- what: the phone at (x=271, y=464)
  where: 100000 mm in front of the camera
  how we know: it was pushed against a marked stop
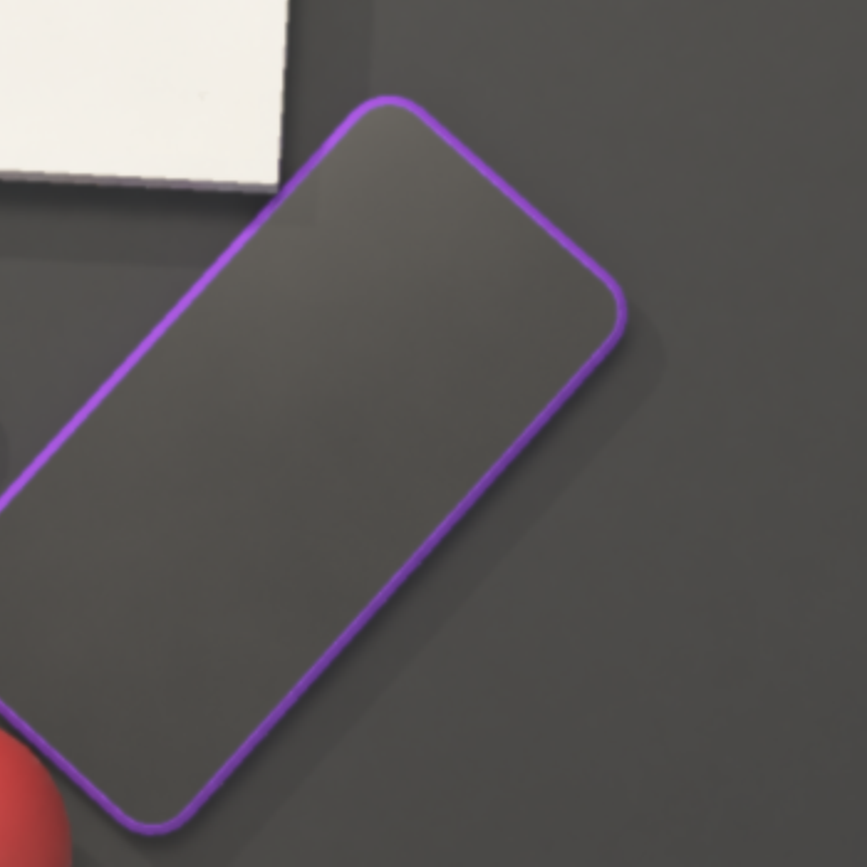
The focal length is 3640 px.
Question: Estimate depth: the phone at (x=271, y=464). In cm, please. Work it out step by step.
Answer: 100000 mm can't be right, so I'll go by the picture.
Real size: about 15.8 cm
Endpoints: (26, 733), (517, 195)
Apparent size = sqrt((517 - 26)^2 + (733 - 195)^2) = 728 px
Depth = focal length * real size / apparent size = 3640 * 15.8 / 728 = 79.0 cm
